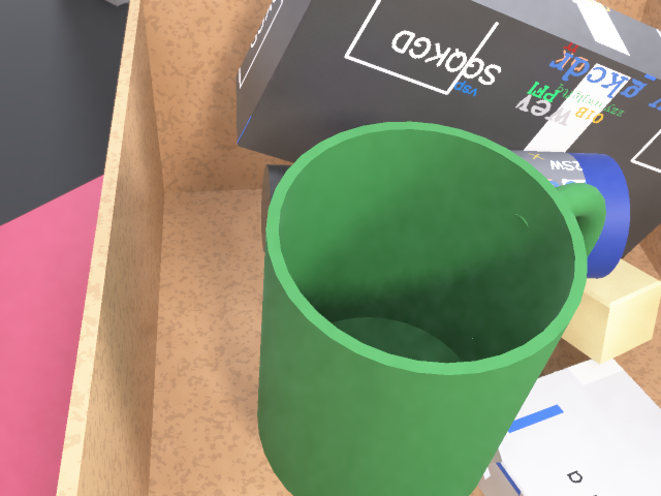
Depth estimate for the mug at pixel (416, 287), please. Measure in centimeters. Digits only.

28.3

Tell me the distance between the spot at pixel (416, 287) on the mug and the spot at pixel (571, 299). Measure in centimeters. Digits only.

9

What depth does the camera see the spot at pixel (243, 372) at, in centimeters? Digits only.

37

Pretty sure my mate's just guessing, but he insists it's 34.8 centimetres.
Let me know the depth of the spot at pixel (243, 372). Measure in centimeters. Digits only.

37

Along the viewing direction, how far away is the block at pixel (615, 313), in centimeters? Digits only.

33

